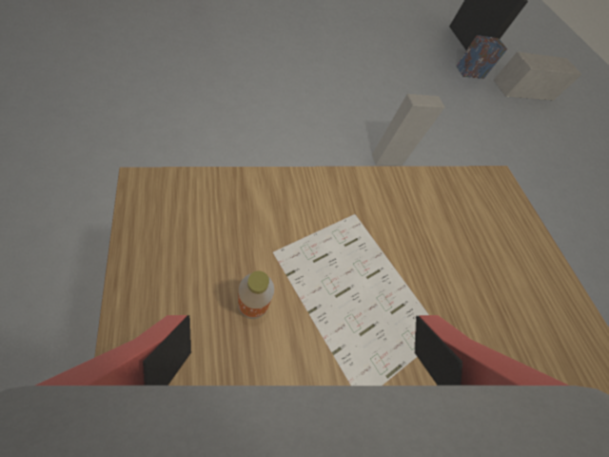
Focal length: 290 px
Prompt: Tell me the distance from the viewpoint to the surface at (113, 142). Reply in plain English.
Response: Its depth is about 154 cm.

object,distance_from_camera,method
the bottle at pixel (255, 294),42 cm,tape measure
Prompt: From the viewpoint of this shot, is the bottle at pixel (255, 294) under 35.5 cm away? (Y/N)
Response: N

